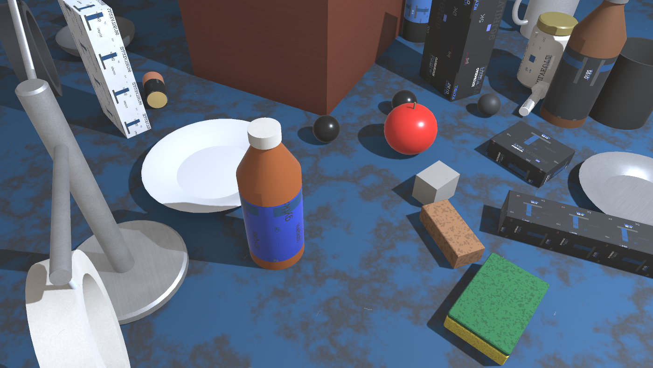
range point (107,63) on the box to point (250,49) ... 205 millimeters
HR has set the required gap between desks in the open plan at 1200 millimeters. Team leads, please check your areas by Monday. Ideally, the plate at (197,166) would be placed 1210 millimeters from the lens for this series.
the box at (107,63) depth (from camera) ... 577 millimeters
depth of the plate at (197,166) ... 609 millimeters
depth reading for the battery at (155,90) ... 689 millimeters
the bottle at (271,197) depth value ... 415 millimeters
